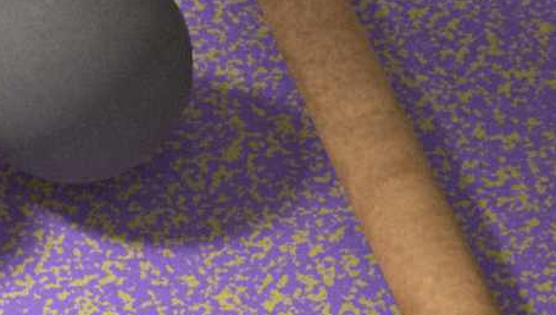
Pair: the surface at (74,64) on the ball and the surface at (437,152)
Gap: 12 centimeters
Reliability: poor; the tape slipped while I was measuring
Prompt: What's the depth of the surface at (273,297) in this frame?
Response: 93.2 centimeters

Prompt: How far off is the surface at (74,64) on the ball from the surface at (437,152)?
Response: 11.8 centimeters

